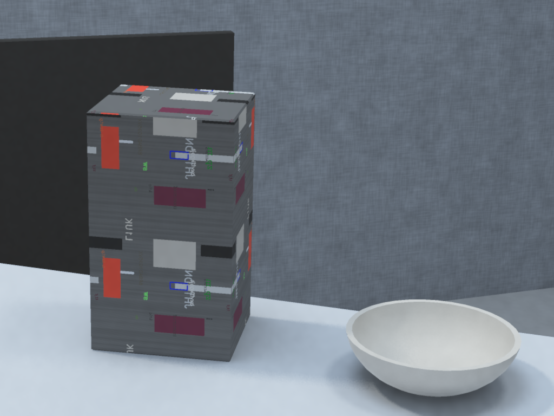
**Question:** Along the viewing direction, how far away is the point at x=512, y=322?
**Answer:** ~350 cm

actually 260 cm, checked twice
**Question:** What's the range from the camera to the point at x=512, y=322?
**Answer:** 260 cm

